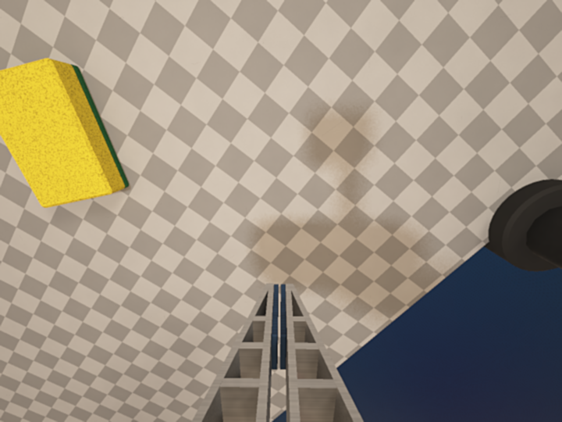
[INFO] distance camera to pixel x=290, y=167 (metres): 0.229
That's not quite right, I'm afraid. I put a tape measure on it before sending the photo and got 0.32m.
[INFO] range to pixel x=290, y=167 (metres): 0.32
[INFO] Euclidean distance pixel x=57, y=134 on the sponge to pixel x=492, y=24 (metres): 0.49
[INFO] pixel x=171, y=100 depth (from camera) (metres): 0.294
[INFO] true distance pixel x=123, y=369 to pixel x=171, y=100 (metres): 0.482
